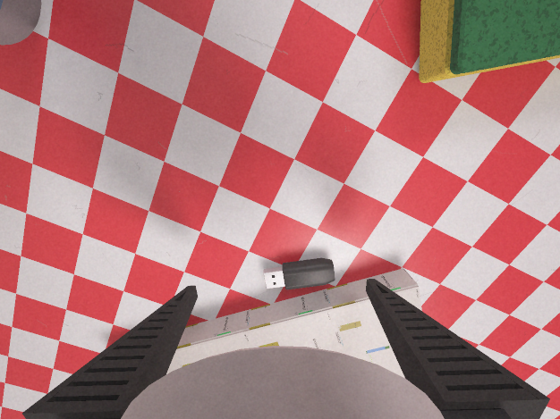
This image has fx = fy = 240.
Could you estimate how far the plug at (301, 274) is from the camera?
about 14.1 cm
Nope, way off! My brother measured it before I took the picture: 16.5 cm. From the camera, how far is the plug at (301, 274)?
16.5 cm
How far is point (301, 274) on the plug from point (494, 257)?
about 14.7 cm
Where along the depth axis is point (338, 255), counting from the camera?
about 17.4 cm
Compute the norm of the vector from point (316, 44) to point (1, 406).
about 41.2 cm
